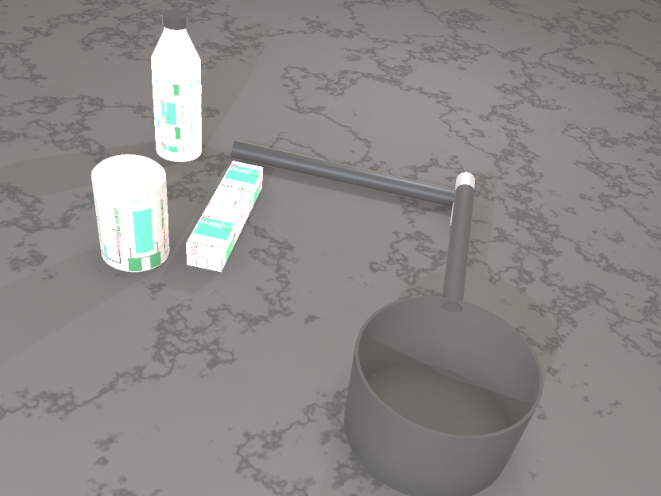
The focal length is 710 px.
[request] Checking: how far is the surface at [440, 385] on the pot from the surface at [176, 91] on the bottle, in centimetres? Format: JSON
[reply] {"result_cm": 50.1}
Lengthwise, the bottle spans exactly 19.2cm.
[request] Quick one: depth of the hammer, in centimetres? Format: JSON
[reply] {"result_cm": 96.8}
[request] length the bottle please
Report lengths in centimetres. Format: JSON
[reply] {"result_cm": 19.2}
